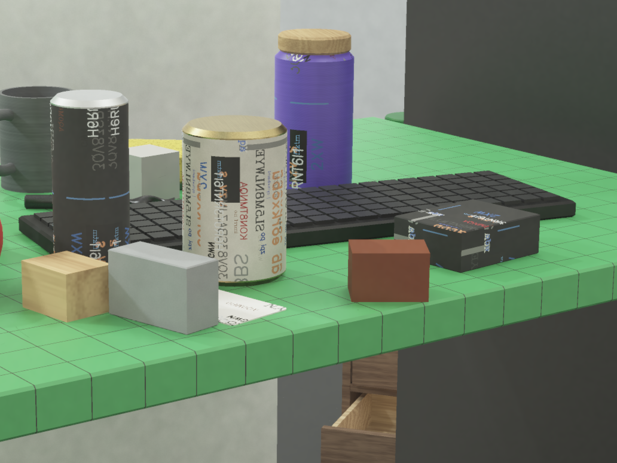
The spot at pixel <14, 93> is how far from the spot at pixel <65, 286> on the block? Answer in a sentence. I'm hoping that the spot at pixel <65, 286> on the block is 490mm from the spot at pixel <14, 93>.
They're about 447mm apart.
